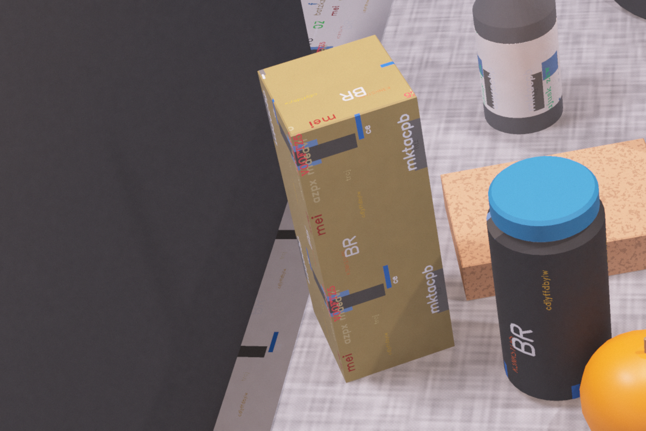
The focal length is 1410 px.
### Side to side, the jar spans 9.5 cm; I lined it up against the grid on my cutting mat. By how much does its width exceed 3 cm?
6.5 cm

